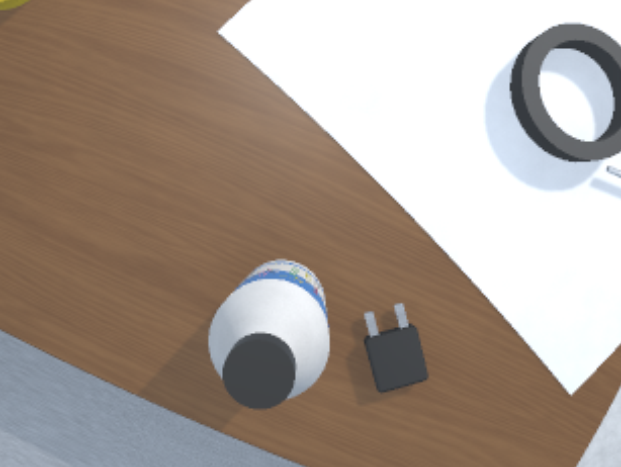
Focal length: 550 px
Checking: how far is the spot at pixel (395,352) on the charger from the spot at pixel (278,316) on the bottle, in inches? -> around 6.1 in
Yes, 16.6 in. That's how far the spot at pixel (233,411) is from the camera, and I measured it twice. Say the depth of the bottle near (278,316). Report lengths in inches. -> around 10.4 in
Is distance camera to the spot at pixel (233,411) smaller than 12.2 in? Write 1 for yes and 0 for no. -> 0
